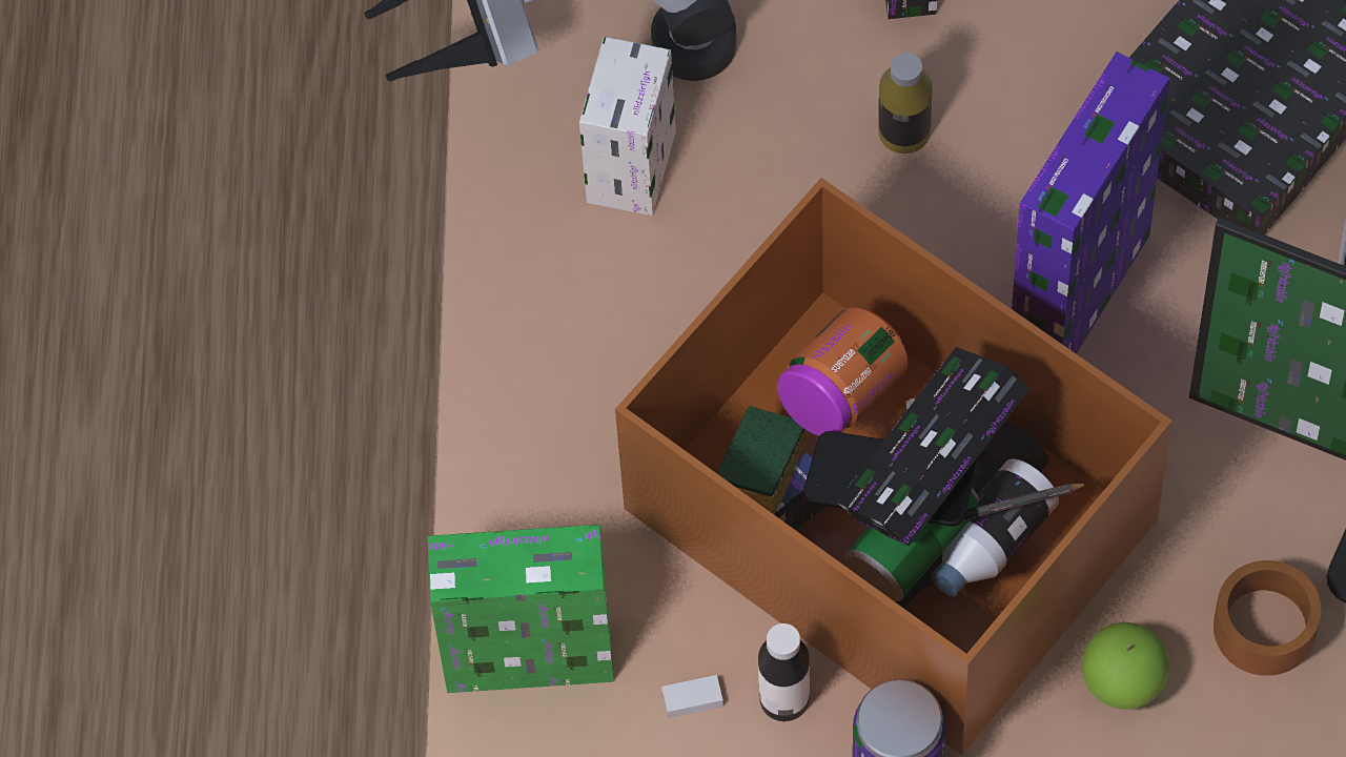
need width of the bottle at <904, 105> 0.05 meters
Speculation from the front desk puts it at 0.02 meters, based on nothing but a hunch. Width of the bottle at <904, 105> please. 0.05 meters
